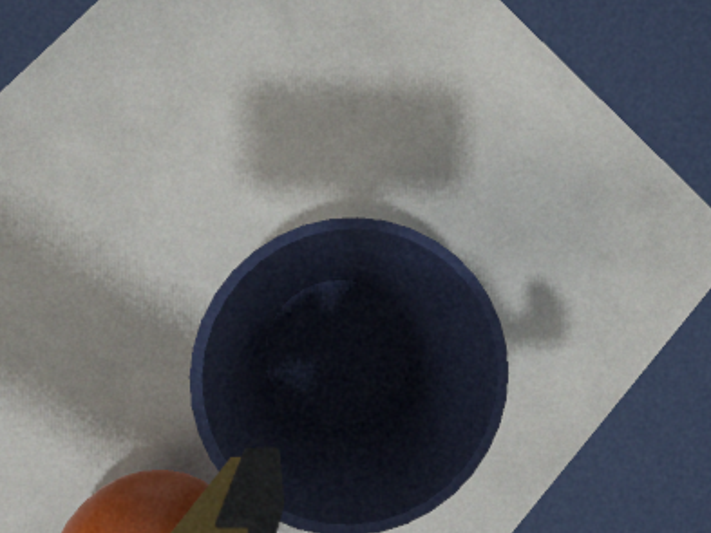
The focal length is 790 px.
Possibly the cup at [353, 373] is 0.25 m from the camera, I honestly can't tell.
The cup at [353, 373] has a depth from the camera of 0.288 m.
